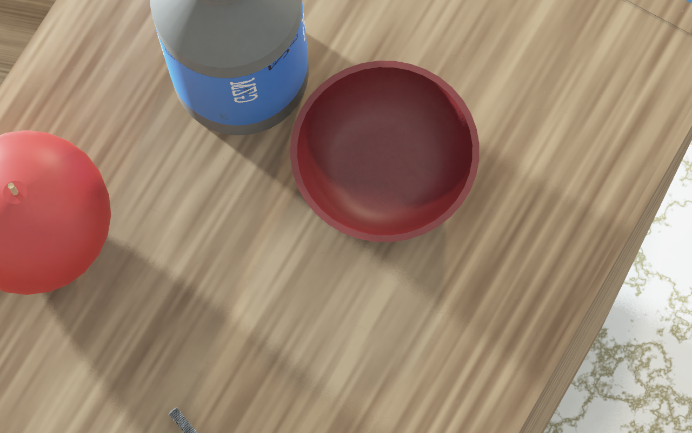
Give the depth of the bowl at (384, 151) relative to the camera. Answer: 92 cm
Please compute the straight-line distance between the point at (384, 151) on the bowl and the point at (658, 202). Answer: 23.5 cm
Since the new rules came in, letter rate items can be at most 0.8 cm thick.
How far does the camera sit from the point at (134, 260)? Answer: 91.3 cm
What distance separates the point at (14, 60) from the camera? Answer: 148.5 cm
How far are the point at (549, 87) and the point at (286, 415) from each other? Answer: 18.6 cm
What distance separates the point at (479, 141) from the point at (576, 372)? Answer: 59.1 cm
